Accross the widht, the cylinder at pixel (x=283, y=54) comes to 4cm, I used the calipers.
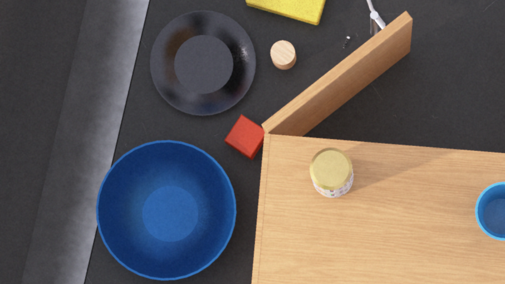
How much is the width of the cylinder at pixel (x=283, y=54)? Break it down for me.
Actual size ≈ 4.0 cm (your figure)
So the width is 4.0 cm.
